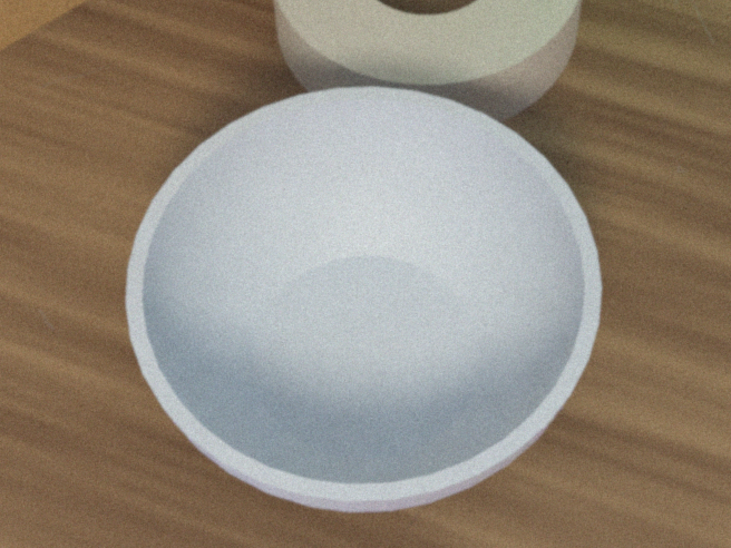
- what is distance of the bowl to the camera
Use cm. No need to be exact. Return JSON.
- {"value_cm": 34}
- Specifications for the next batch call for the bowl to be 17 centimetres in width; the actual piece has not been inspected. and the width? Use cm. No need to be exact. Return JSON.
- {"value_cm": 9}
